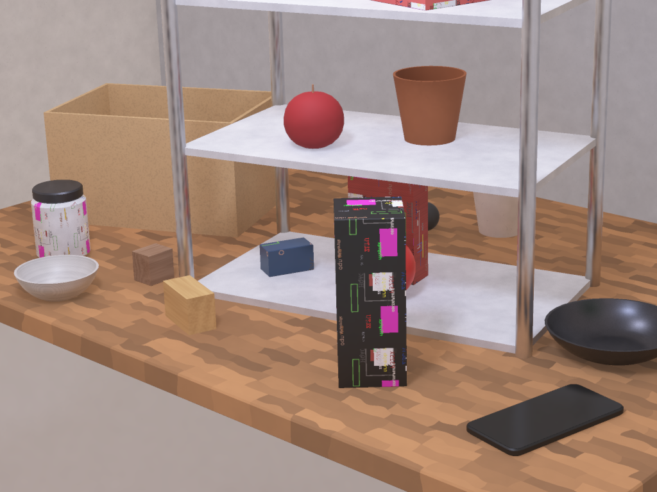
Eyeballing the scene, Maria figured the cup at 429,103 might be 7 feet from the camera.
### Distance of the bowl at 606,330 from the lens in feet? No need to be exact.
about 5 feet

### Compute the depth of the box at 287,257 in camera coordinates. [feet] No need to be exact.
about 6 feet

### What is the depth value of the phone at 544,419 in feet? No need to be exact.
about 5 feet

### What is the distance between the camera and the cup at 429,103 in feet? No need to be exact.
about 5 feet

